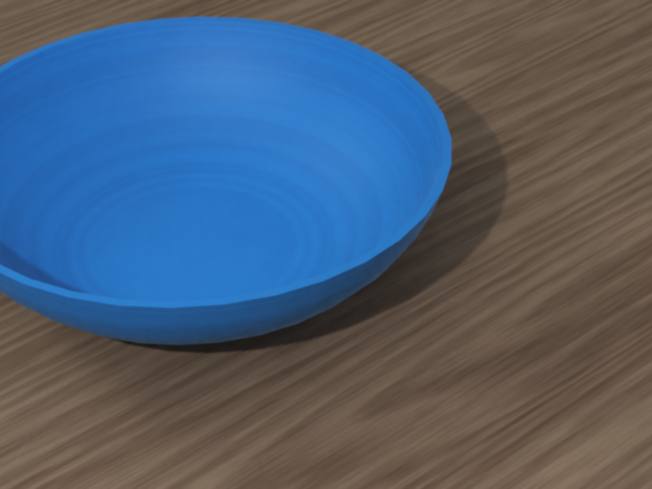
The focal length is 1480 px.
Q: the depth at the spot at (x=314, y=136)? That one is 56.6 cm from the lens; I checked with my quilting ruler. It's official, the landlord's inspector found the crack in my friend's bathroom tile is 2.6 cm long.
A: You said it's 56.6 cm.
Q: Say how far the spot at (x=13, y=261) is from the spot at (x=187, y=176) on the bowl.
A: Straight line: 8.7 cm.
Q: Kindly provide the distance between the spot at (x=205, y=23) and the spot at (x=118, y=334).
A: 16.9 cm
